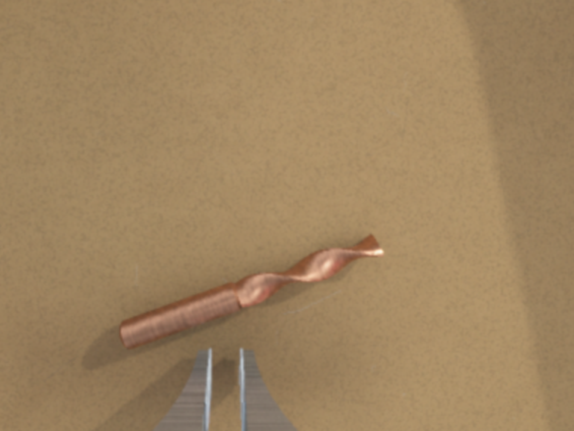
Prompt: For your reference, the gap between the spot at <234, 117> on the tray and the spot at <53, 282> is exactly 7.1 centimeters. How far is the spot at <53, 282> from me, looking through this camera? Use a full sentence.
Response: The spot at <53, 282> has a depth from the camera of 12.2 centimeters.

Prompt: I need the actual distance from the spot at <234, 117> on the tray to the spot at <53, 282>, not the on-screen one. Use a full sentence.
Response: A straight line from the spot at <234, 117> on the tray to the spot at <53, 282> would be 7.1 centimeters long.

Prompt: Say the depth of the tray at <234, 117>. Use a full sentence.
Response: The distance between the lens and the tray at <234, 117> is 12.1 centimeters.

